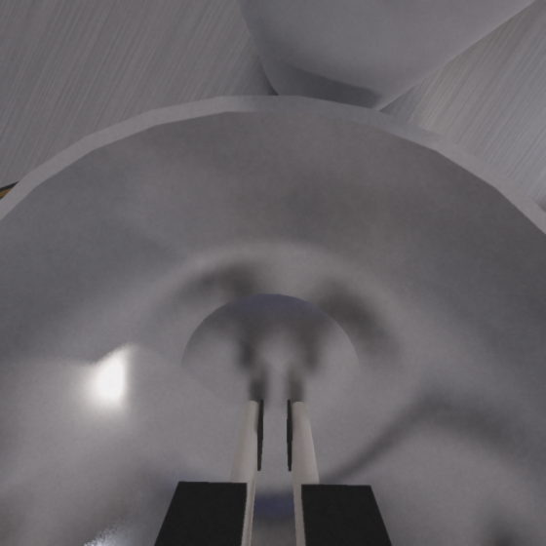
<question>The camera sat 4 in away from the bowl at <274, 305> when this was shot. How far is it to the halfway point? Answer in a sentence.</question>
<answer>It works out to 2 in.</answer>
